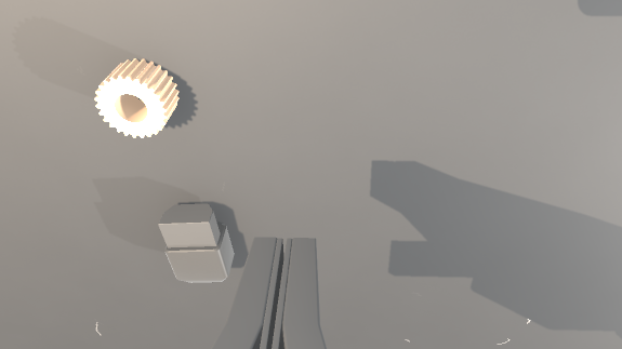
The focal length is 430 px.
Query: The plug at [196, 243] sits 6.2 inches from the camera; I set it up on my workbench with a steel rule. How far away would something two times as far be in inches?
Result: 12.4
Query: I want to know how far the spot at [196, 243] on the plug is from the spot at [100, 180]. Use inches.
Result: 1.6
